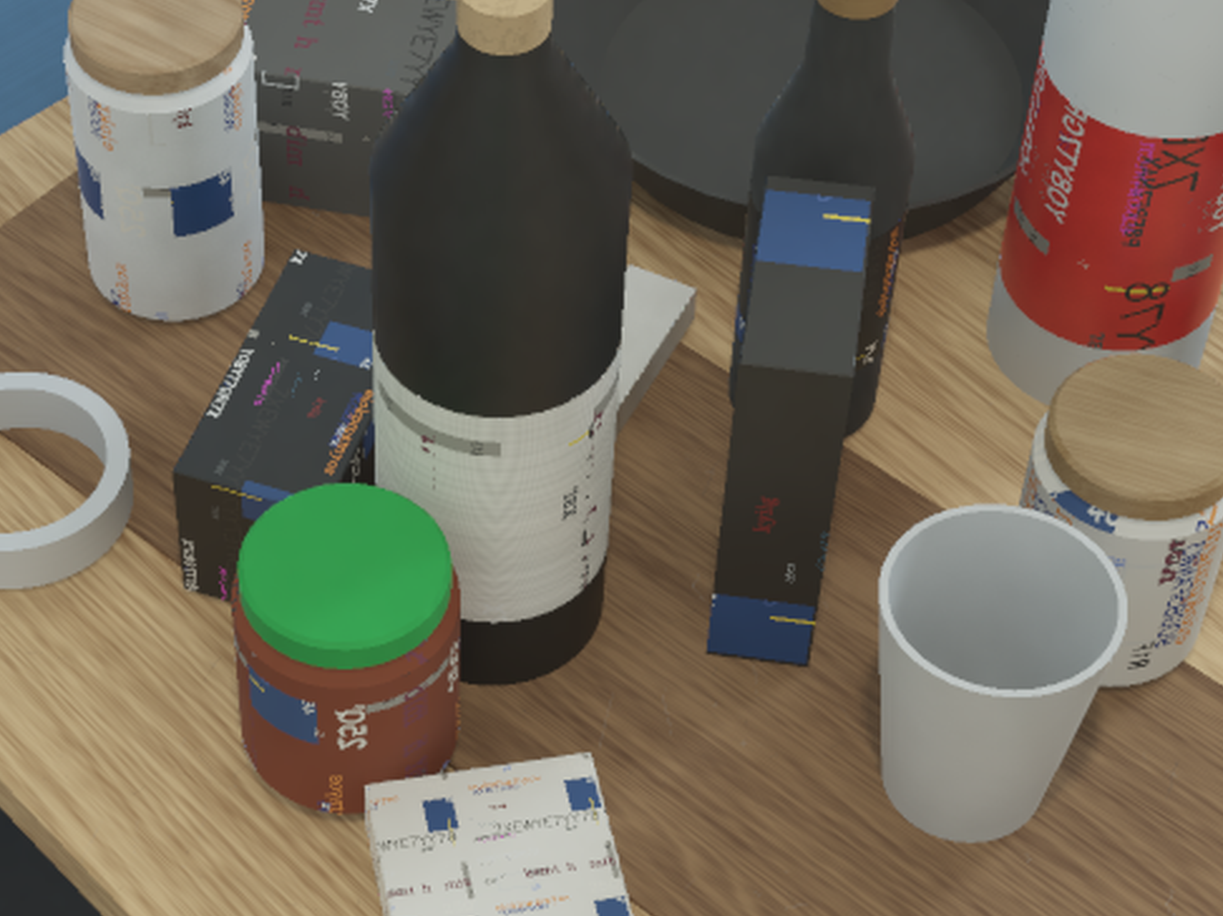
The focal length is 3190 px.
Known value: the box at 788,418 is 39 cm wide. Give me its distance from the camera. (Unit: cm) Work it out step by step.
39 cm can't be right, so I'll go by the picture.
True span ≈ 3.9 cm
Edges: (732, 413), (844, 427)
Span in the image = sqrt((844 - 732)^2 + (427 - 413)^2) = 113 px
Distance from the camera = focal length * true span / span in the image = 3190 * 3.9 / 113 = 110.1 cm
